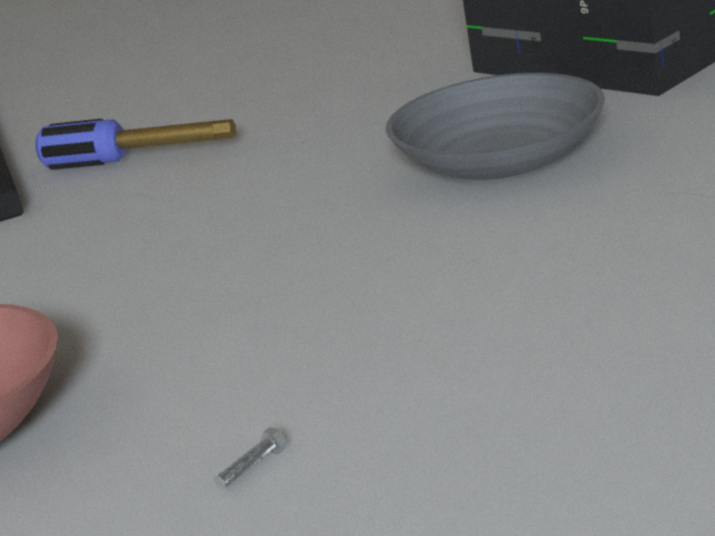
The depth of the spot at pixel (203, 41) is 92.9 cm.
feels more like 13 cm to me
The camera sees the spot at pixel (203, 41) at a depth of 92.9 cm.
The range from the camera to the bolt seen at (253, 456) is 44.8 cm.
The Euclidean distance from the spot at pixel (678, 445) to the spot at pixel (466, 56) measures 41.7 cm.
